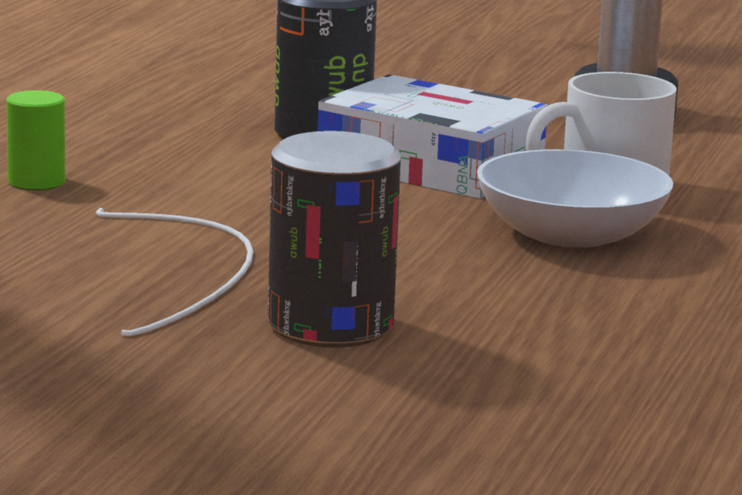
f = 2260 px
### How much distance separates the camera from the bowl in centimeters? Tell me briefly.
Estimated at 155 centimeters.

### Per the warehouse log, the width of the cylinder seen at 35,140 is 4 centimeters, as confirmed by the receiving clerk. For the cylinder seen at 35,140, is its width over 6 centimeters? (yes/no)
no

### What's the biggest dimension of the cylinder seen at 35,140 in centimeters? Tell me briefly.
7 centimeters end to end.

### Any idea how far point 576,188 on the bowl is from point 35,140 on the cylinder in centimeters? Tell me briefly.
I get 38 centimeters.

